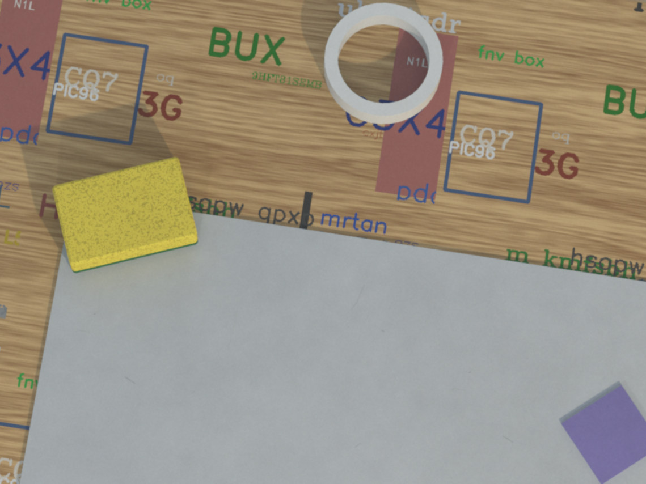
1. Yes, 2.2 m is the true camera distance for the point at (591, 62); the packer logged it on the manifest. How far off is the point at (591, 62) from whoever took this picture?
That's given as 2.2 m.
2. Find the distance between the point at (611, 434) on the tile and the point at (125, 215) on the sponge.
It comes to 0.43 m.
